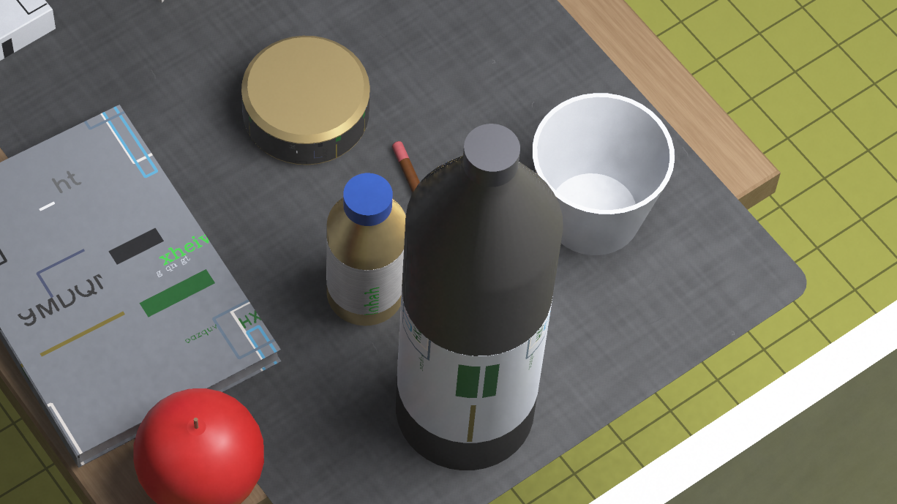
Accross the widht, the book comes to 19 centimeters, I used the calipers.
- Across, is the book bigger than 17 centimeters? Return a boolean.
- true
